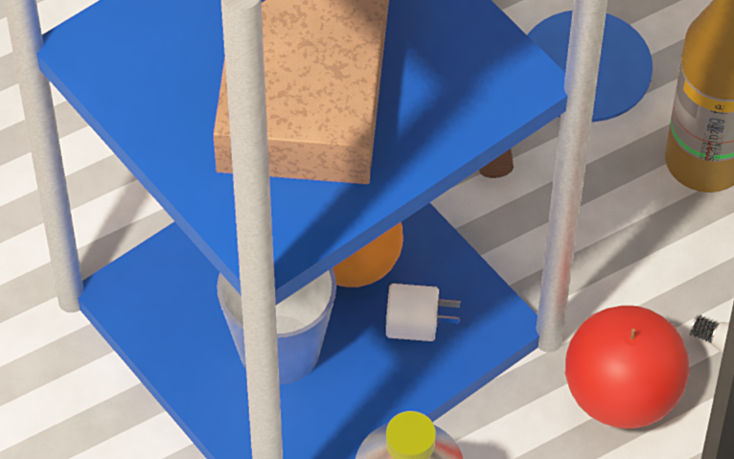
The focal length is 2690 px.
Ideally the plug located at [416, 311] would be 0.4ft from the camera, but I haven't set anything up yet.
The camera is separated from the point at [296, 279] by 5ft.
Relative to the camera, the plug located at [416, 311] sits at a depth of 5.9ft.
